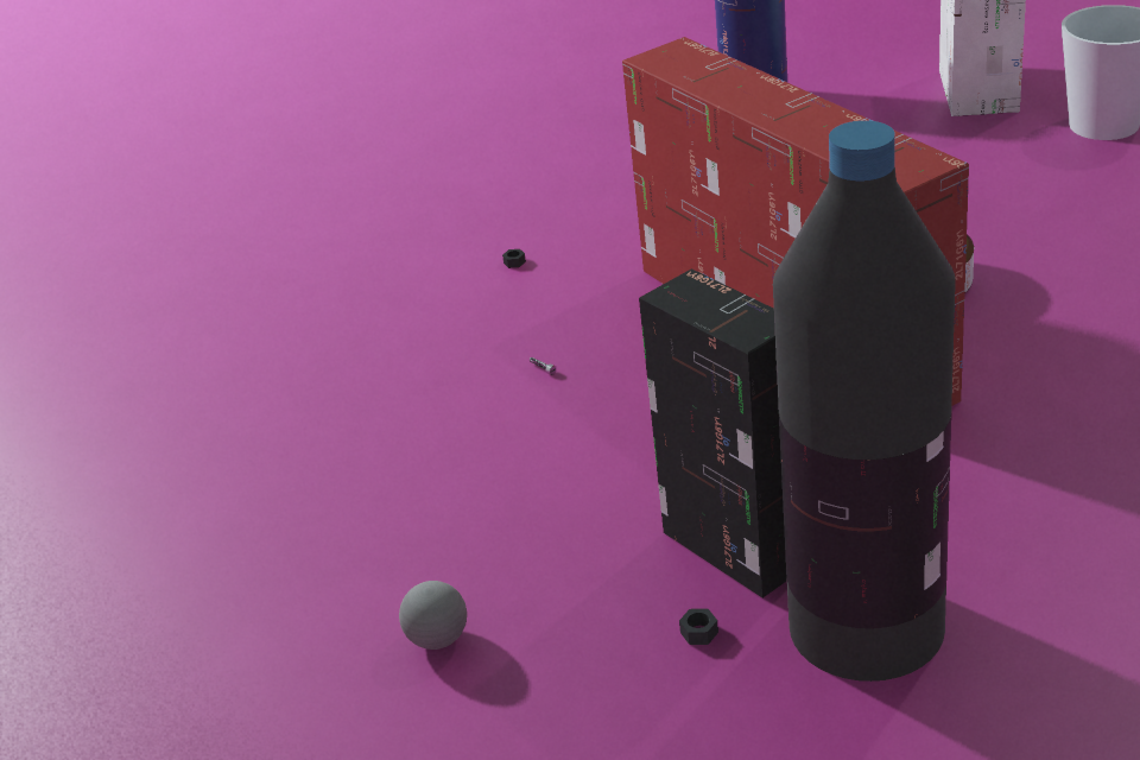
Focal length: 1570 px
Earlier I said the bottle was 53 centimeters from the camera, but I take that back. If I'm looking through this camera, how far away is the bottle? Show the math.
Physical span: about 8.5 cm
Edges: (778, 400), (951, 400)
Span in pixels = 951 - 778 = 173 px
Distance from the camera = focal length * physical span / span in pixels = 1570 * 8.5 / 173 = 77.1 cm
